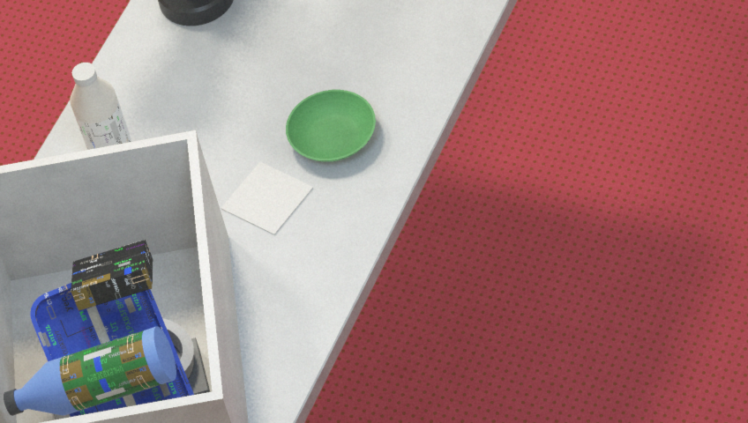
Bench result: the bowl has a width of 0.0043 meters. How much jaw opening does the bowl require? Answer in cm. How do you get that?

0.0043 meters can't be right, so I'll go by the picture.
Distance from the camera ≈ 344.6 cm
Edges: (286, 126), (374, 126)
Span in the image = 374 - 286 = 88 px
Focal length ≈ 2610 px
Actual span = distance from the camera × span in the image / focal length = 344.6 × 88 / 2610 = 11.6 cm
